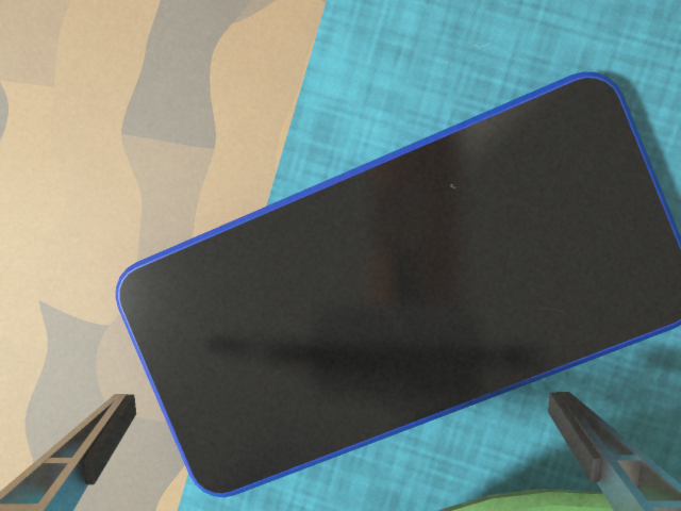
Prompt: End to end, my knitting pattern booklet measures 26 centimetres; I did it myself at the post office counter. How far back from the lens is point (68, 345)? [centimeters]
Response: 19.5 centimetres

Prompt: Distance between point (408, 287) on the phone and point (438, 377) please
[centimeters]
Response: 2.6 centimetres

